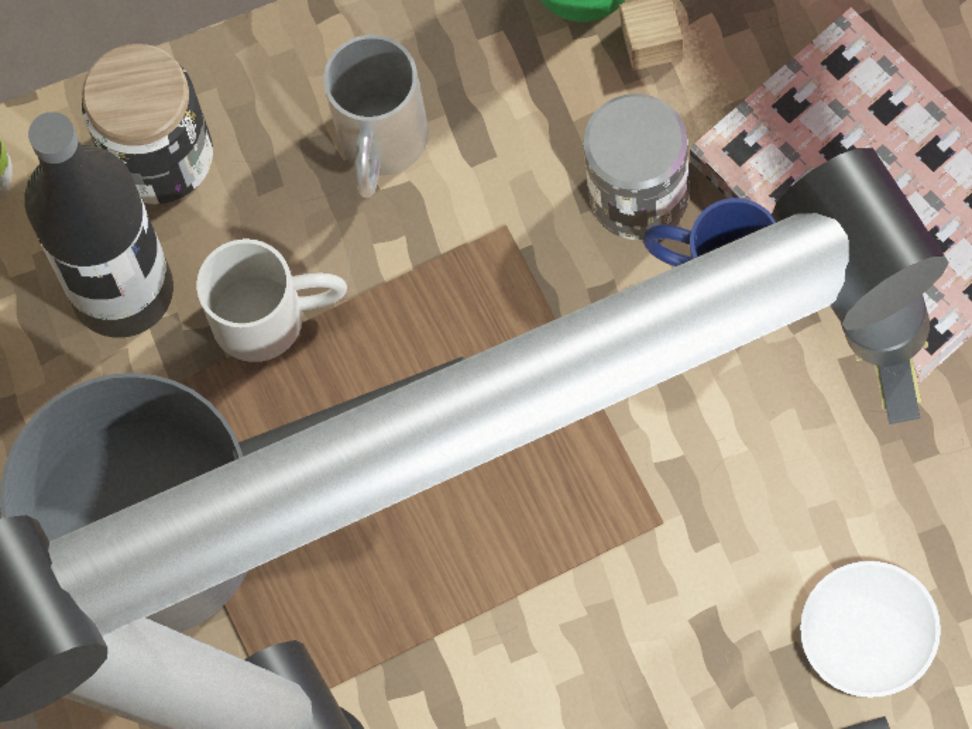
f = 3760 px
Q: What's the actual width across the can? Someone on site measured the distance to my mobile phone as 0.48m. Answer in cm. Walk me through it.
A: Depth ≈ 266.6 cm
Opposite edges: (586, 168), (688, 164)
Apparent span = √((688 - 586)² + (168 - 164)²) = 102 px
True span = depth · apparent span / focal length = 266.6 · 102 / 3760 = 7.2 cm
